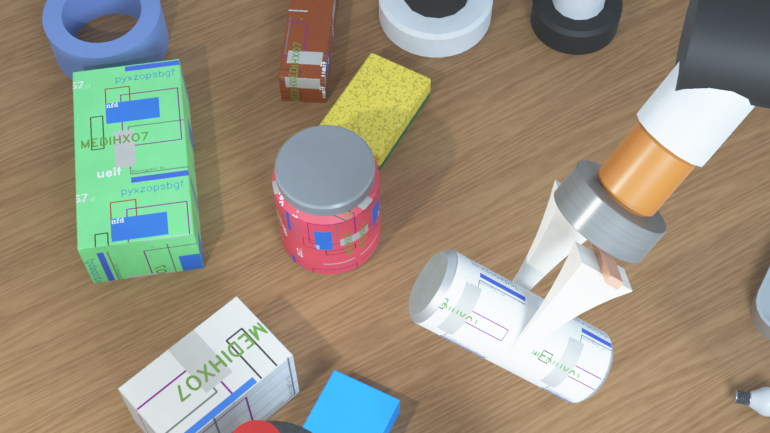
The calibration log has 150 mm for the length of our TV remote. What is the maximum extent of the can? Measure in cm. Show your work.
Distance: about 77.5 cm
Edge pixels: (417, 277), (606, 376)
Size in pixels = sqrt((606 - 417)^2 + (376 - 277)^2) = 213 px
Focal length: about 1180 px
Actual size = distance * size in pixels / focal length = 77.5 * 213 / 1180 = 14.0 cm
